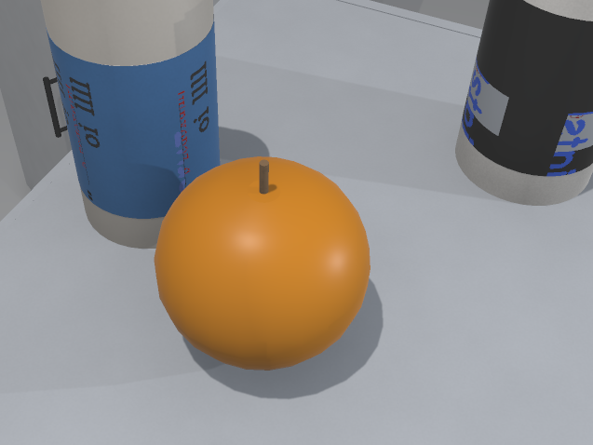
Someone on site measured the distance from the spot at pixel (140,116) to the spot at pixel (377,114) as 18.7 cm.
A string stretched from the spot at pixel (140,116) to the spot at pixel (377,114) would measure 18.7 cm.
